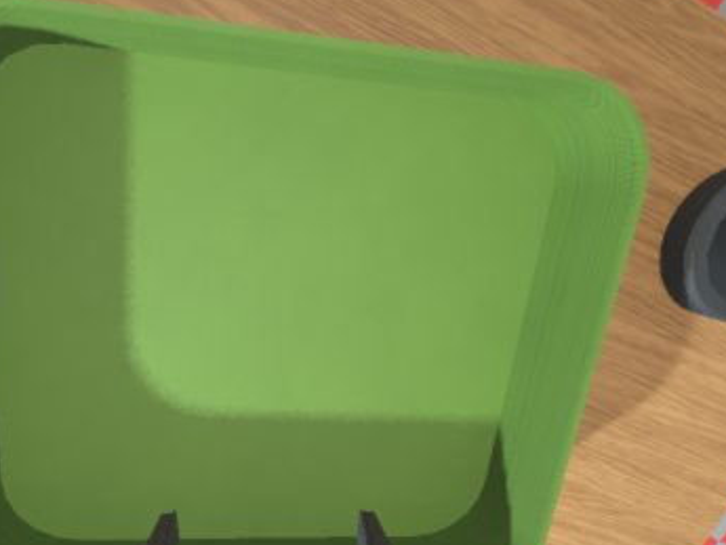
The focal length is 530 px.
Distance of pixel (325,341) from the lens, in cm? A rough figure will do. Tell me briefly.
The distance from the camera to pixel (325,341) is 30 centimeters.

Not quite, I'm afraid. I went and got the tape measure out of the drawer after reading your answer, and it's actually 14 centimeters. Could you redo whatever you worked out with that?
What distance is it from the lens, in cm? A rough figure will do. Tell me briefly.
Pixel (325,341) is at a depth of 14 centimeters.

